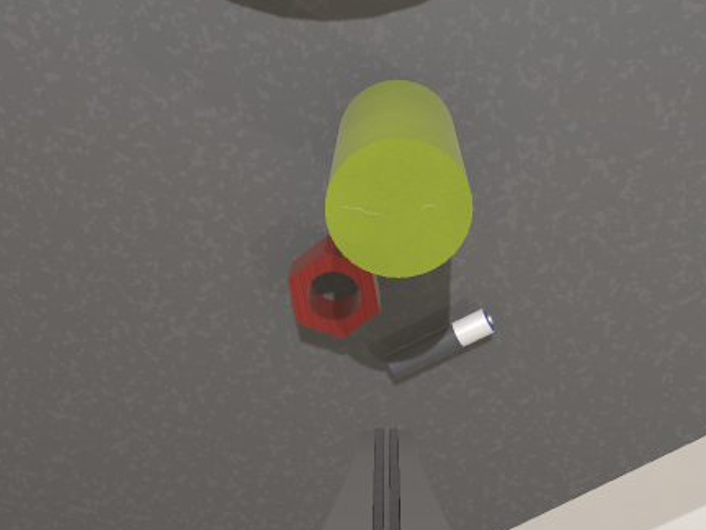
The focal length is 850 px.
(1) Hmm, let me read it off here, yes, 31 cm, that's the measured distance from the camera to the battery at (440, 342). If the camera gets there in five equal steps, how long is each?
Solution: That comes to 6.2 cm.
